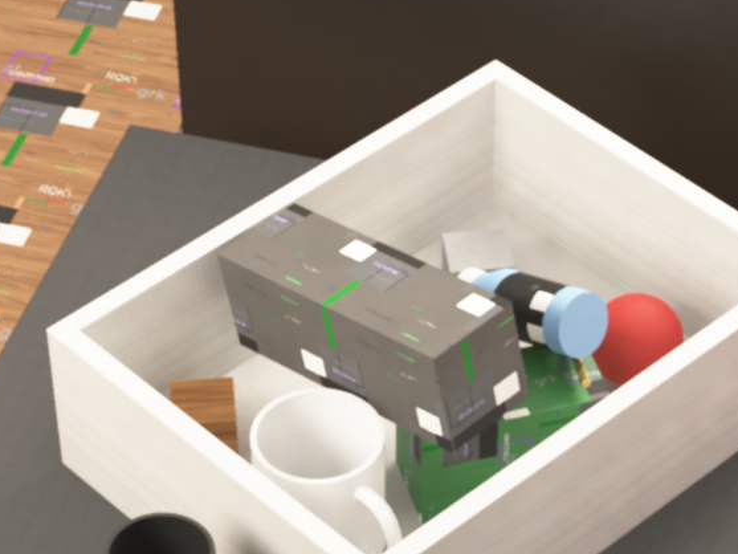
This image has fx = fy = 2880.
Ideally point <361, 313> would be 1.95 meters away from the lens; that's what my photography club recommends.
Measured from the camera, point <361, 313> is 1.77 meters away.
